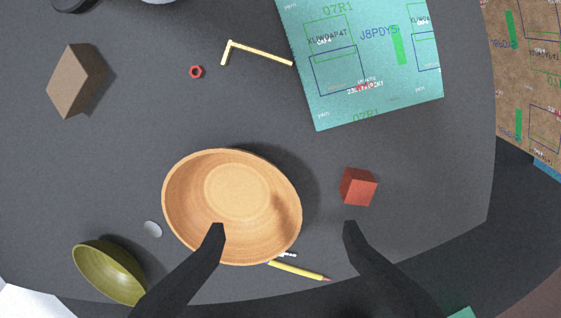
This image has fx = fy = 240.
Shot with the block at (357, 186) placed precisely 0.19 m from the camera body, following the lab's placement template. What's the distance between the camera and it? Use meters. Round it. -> 0.19 m from the camera.
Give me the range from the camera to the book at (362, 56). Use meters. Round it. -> It's 0.16 m away.
